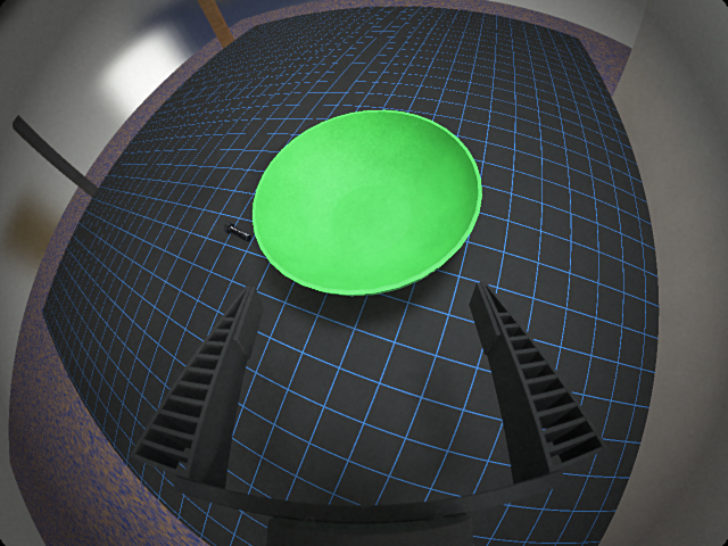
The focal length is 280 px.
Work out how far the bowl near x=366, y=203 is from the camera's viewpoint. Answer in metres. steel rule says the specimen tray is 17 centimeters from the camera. I'd say 0.278m.
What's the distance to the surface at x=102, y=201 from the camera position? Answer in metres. Roughly 0.433m from the viewpoint.
